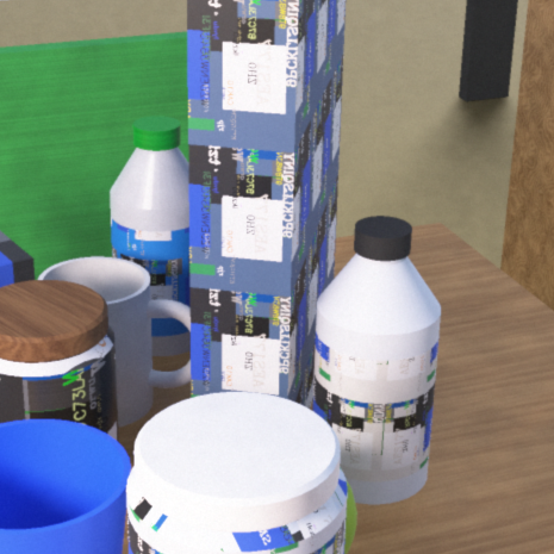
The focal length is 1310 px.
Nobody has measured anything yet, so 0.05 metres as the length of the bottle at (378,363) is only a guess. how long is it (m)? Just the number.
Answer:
0.16
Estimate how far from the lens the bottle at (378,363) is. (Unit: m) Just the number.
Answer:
0.68
